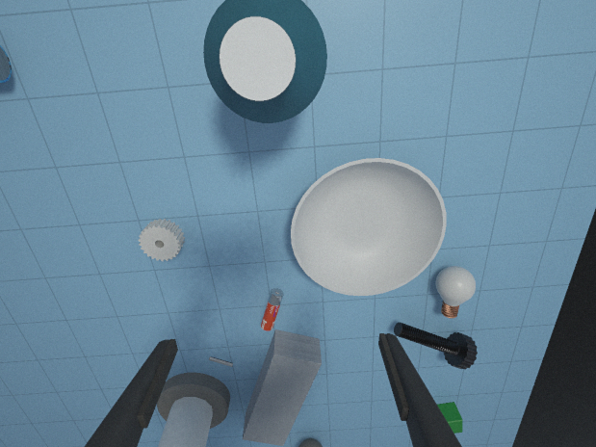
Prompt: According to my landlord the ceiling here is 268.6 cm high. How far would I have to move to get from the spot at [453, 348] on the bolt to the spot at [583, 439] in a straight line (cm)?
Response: Around 187.6 cm, point to point.

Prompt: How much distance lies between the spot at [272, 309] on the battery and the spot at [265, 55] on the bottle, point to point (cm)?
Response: ~28 cm

